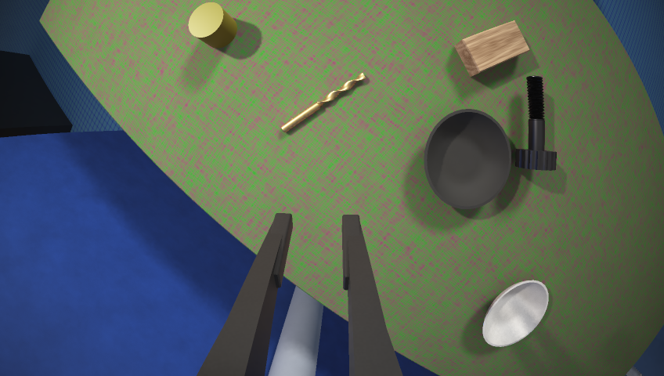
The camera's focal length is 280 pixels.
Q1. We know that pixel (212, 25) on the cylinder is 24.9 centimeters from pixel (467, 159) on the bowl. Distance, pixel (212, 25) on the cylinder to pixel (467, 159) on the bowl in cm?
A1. 24.9 cm

